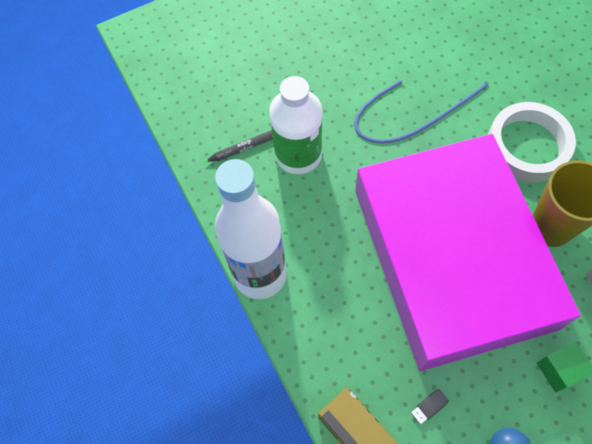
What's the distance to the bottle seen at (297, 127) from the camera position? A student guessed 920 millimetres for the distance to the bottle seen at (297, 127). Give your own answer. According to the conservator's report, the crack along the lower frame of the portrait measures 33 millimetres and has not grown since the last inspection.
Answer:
659 millimetres.
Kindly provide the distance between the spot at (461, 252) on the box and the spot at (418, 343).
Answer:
105 millimetres.
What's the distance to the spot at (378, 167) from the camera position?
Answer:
681 millimetres.
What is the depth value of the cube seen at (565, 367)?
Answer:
608 millimetres.
